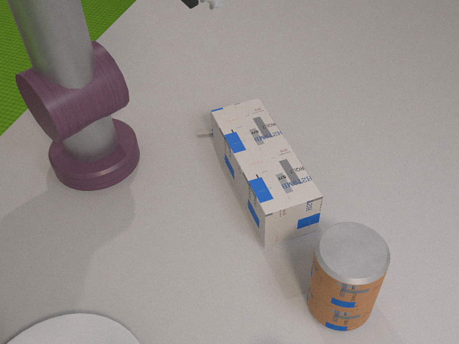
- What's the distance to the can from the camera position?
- 46 cm
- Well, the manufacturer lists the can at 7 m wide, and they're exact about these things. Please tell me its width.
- I think there's been a mix-up: it looks like 7 cm, not 7 m.
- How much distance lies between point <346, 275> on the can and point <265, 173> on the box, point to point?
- 19 cm
